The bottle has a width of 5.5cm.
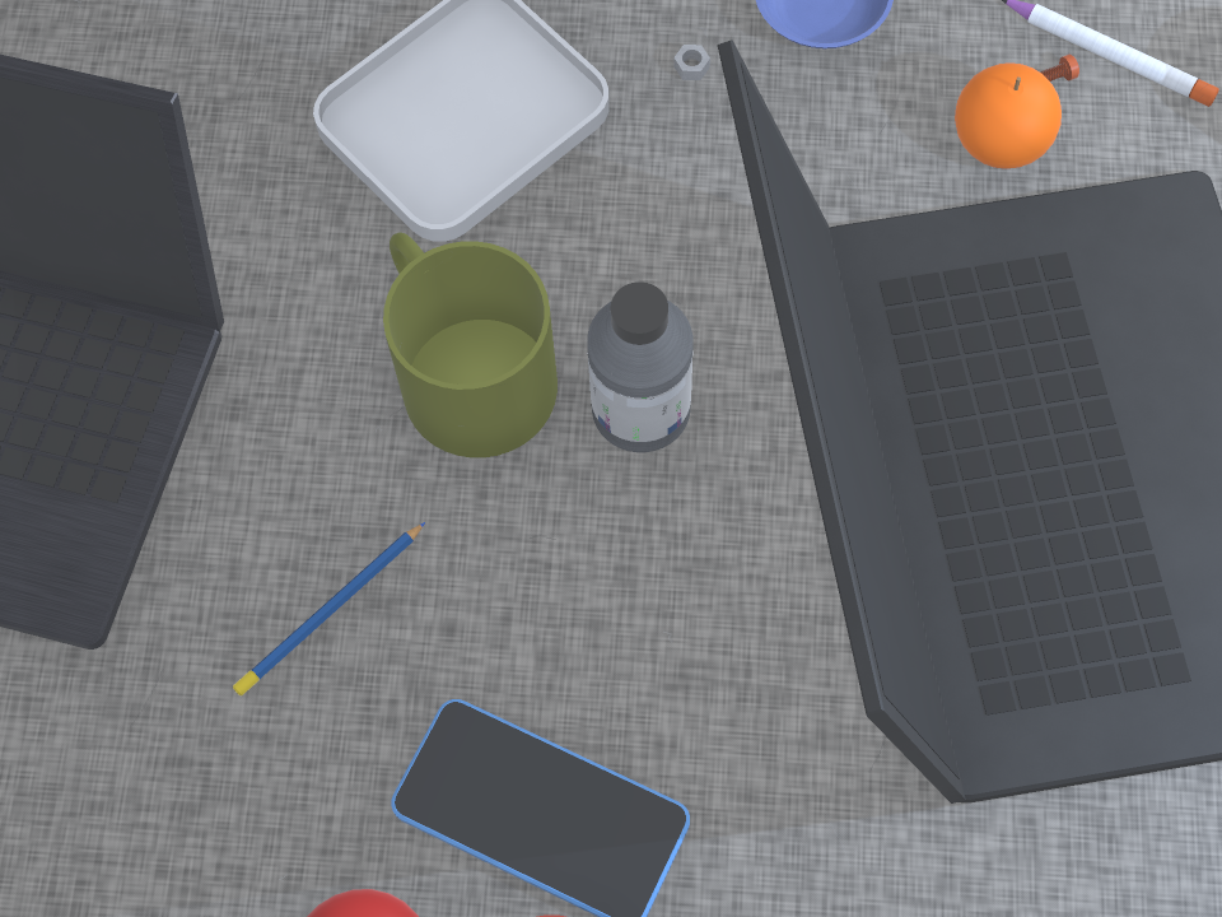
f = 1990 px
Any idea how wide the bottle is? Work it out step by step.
Physical span ≈ 5.5 cm (as stated)
There's nothing to calculate: the width is 5.5 cm.
